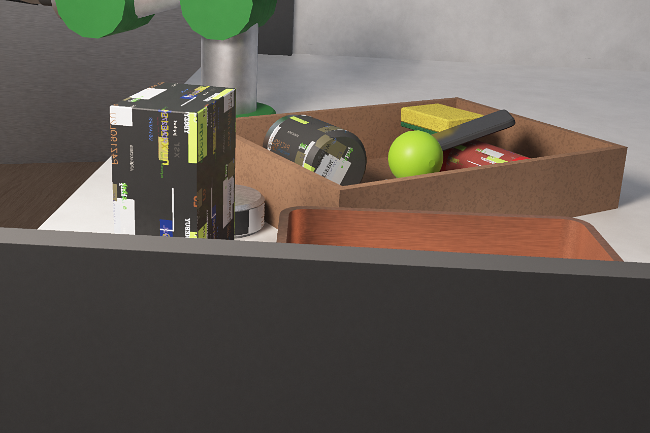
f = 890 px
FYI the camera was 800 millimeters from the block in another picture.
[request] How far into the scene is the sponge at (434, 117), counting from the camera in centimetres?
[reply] 112.4 centimeters.
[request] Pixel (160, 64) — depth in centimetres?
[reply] 432.2 centimeters.
